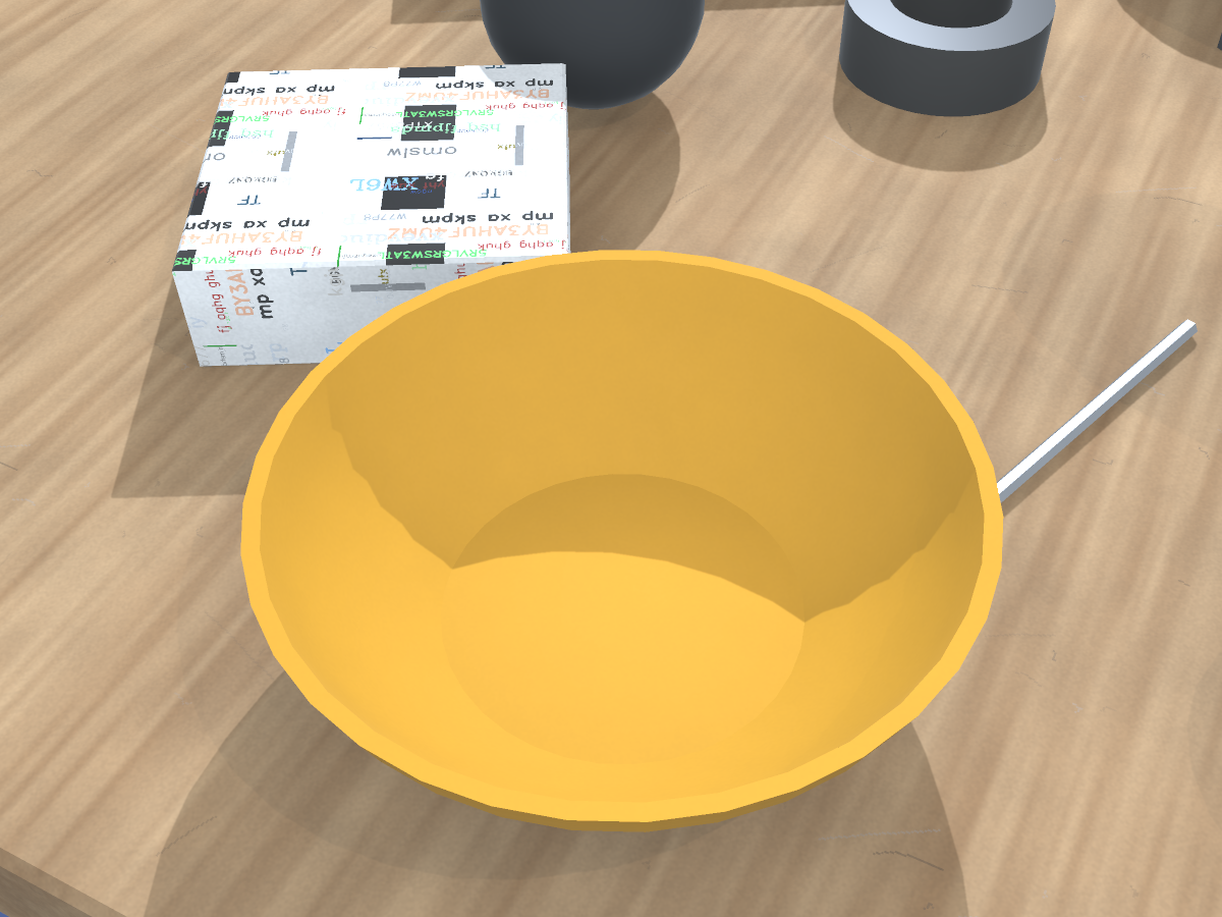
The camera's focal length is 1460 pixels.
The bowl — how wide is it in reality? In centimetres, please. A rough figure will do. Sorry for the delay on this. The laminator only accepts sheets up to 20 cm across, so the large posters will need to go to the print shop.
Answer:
Something like 12 cm.
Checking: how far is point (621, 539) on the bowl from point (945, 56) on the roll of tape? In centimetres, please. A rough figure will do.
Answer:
About 17 cm apart.
